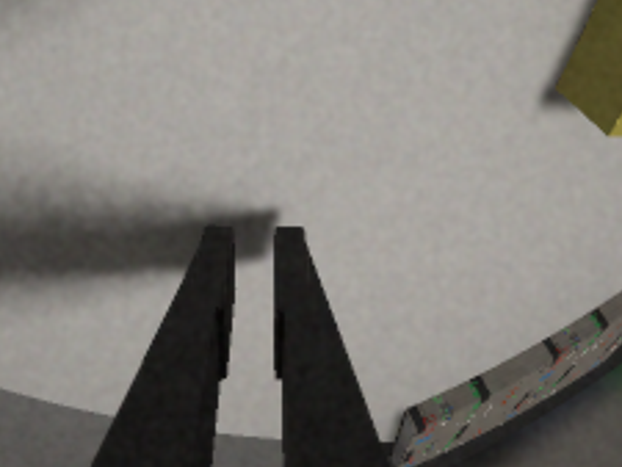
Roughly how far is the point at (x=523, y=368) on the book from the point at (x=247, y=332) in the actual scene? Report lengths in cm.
Close to 23.3 cm.

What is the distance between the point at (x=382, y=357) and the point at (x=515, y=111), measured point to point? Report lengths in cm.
I get 13.1 cm.

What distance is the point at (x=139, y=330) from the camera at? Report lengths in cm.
14.3 cm or so.

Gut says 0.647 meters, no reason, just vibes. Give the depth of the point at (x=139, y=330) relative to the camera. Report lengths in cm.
Depth: 14.3 cm.

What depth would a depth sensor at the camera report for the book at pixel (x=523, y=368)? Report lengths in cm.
It's roughly 31.9 cm from the lens.

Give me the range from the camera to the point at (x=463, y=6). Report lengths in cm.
It's roughly 9.5 cm from the lens.

